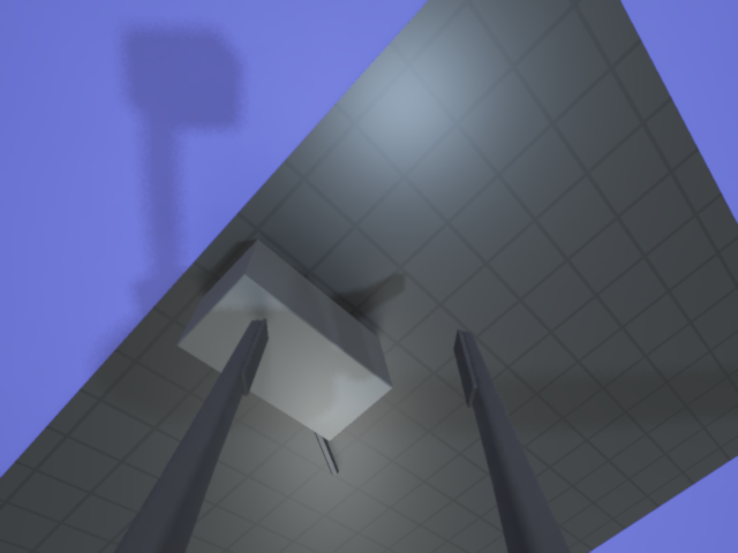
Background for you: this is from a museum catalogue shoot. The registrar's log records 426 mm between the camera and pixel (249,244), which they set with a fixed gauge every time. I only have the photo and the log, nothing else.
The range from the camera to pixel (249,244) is 426 mm.
